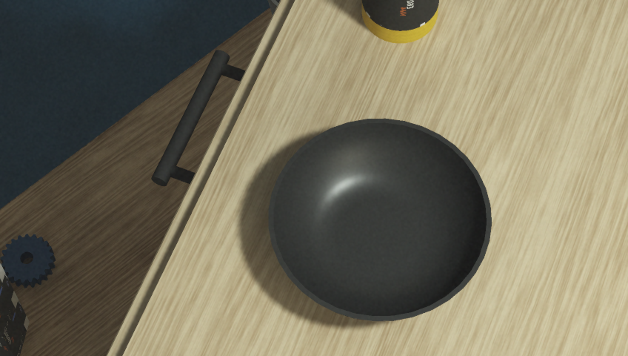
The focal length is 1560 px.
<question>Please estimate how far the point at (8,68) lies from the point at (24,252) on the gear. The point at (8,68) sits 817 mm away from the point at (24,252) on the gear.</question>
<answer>817 mm</answer>
